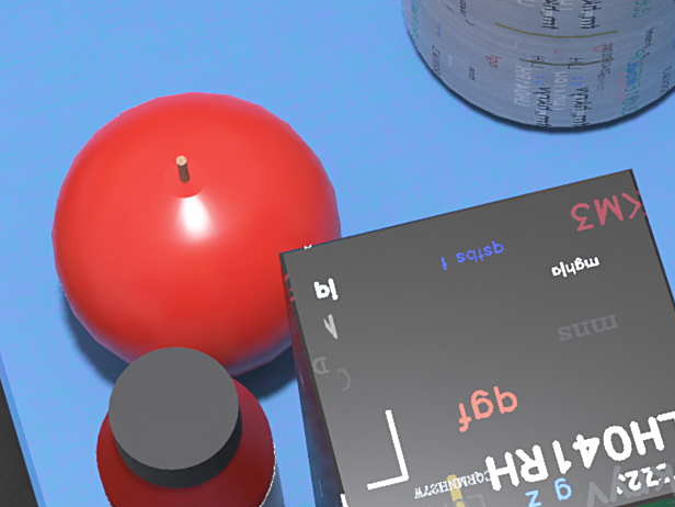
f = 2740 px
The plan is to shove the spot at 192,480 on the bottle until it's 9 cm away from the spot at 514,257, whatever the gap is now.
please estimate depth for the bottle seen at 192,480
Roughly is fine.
The distance between the lens and the bottle seen at 192,480 is 63 cm.
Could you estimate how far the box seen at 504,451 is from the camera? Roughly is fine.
The distance from the camera to the box seen at 504,451 is 53 cm.
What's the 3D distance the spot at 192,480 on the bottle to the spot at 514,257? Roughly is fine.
A string stretched from the spot at 192,480 on the bottle to the spot at 514,257 would measure 12 cm.
